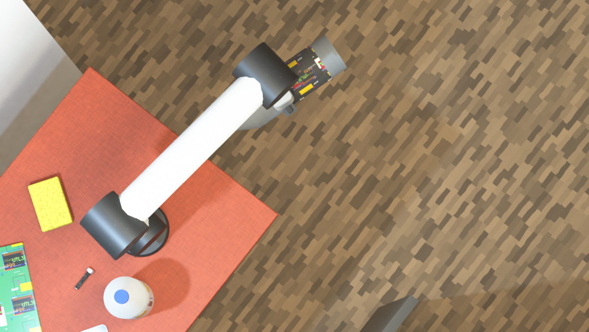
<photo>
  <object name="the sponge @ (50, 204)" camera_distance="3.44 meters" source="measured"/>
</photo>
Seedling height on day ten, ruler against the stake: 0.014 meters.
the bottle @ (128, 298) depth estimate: 3.2 meters
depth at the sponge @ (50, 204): 3.44 meters
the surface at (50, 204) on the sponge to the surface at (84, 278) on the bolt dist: 0.15 meters
